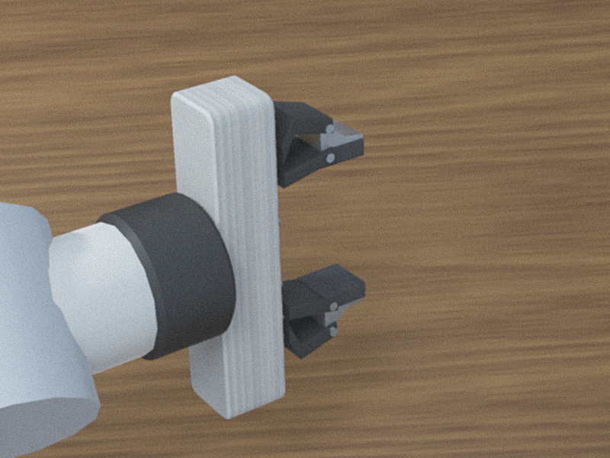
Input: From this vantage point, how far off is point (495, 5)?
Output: 101.1cm
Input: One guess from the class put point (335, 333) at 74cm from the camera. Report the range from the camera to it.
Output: 78.1cm
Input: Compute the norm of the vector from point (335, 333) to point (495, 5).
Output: 32.2cm
